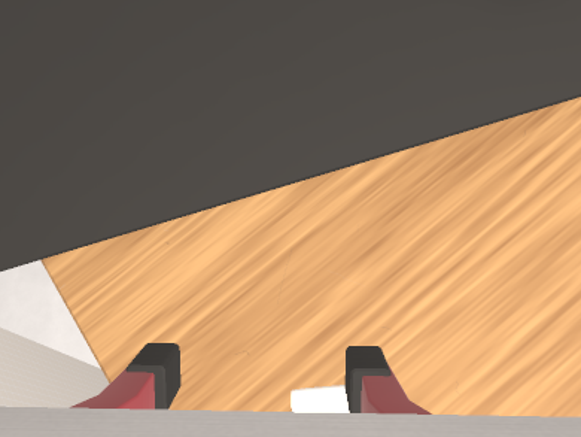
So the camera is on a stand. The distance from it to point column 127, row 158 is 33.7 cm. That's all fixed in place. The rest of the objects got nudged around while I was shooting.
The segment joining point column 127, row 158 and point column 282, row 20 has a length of 13.5 cm.
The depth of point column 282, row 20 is 36.3 cm.
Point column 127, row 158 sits 33.7 cm from the camera.
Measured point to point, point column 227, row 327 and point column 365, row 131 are 13.2 cm apart.
